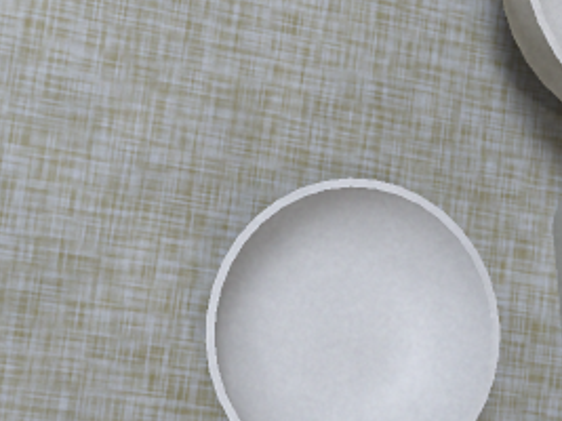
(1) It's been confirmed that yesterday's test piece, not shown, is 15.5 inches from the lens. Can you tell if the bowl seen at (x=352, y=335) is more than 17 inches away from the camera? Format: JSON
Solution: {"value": false}
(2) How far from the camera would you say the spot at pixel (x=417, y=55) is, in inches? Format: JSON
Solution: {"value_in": 13.1}
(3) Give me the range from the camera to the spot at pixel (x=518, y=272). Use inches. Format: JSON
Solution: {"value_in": 13.2}
